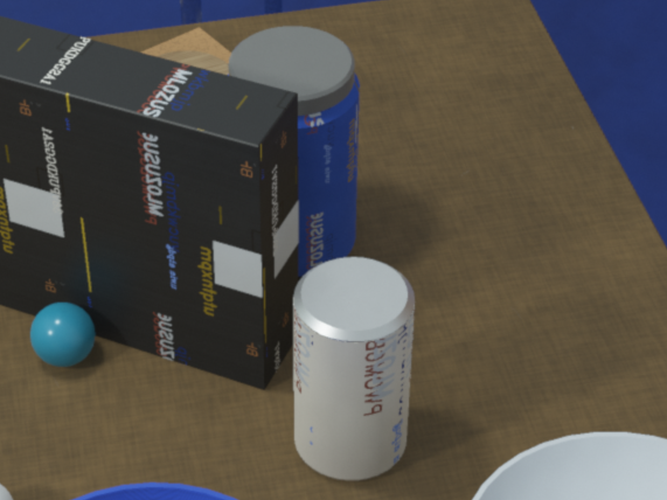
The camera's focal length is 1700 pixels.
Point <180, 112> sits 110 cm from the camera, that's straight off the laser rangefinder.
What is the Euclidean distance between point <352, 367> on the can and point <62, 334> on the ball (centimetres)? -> 24.3 cm
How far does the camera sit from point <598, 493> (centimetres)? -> 113.8 cm
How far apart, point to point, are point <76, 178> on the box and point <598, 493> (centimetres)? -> 41.3 cm
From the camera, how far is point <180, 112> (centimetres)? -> 110 cm
